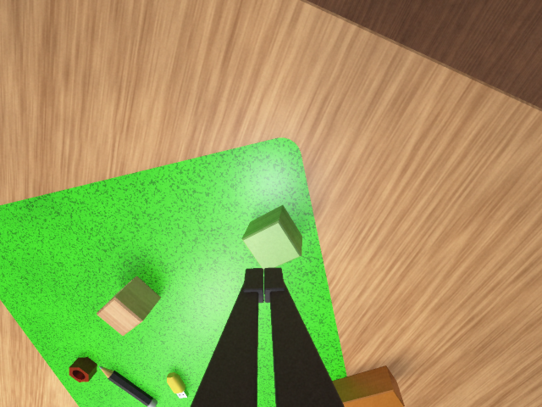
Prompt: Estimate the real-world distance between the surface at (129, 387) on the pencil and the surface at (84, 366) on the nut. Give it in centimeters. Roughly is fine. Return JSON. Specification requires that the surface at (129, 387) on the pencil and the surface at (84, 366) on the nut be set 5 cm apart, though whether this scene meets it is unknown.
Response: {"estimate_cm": 6}

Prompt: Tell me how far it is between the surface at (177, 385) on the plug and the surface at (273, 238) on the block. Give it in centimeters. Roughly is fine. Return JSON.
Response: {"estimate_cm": 25}

